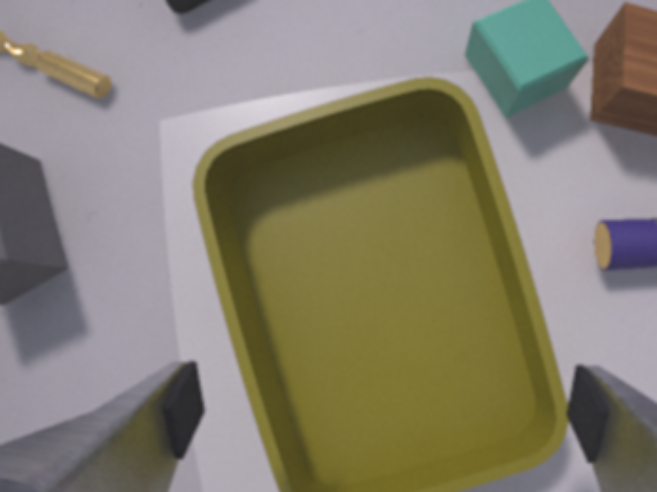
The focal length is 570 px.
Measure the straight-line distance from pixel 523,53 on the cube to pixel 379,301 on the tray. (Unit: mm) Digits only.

99

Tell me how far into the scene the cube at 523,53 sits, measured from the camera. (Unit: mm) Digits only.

175

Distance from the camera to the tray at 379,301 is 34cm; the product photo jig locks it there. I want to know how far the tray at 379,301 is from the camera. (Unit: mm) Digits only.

340

